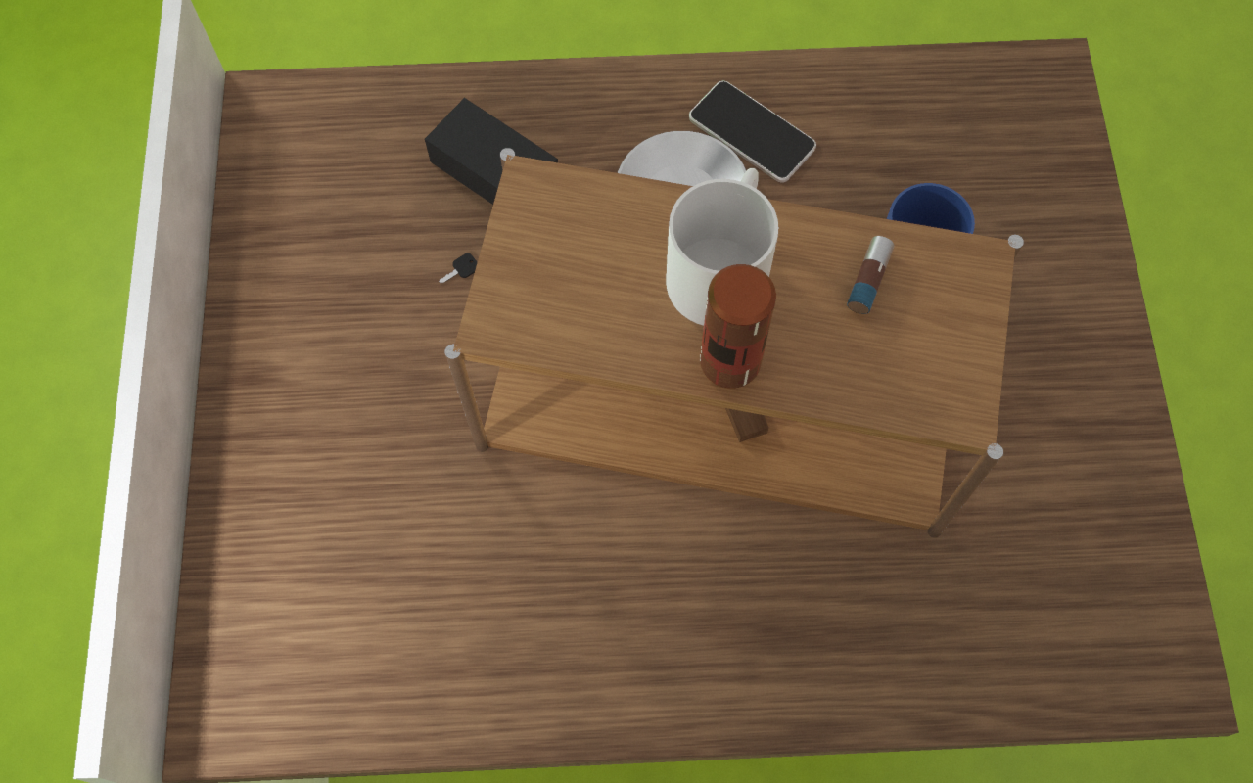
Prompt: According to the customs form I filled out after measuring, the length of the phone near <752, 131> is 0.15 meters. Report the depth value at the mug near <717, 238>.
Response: 1.256 meters

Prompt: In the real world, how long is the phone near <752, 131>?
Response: 0.15 meters

